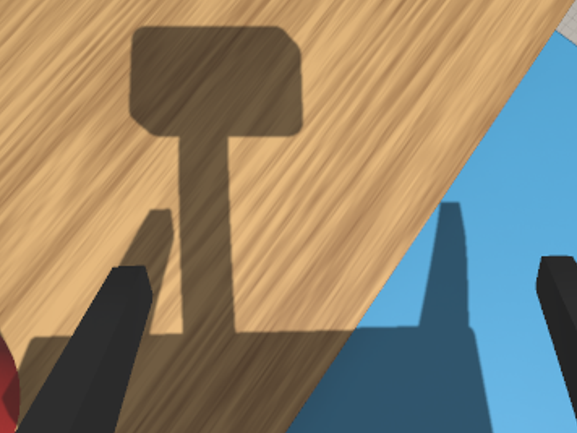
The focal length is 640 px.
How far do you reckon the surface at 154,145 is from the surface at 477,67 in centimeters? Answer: 12.3 centimetres
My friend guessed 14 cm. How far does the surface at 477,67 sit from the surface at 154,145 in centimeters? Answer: 12.3 centimetres
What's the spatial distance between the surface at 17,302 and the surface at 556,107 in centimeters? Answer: 20.4 centimetres
